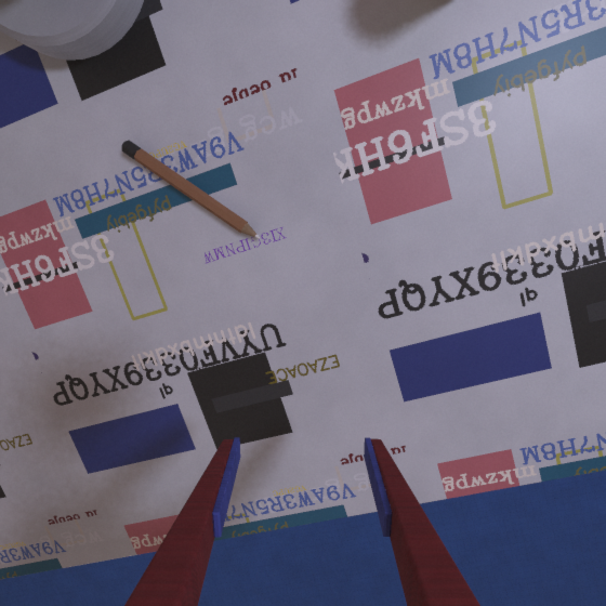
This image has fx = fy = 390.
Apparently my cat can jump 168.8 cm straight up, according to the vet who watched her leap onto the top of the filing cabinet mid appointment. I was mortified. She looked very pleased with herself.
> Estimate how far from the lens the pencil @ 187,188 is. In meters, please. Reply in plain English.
Somewhere near 0.203 m.
